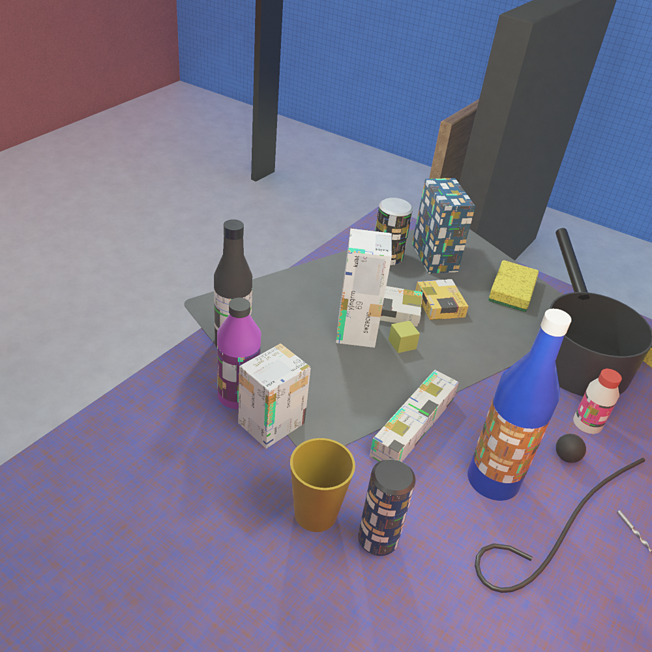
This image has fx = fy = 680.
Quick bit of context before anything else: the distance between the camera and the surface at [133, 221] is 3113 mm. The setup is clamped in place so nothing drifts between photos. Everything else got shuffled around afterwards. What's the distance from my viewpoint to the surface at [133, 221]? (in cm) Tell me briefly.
Depth: 311.3cm.
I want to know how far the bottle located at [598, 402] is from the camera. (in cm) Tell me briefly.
It's 103.3cm away.
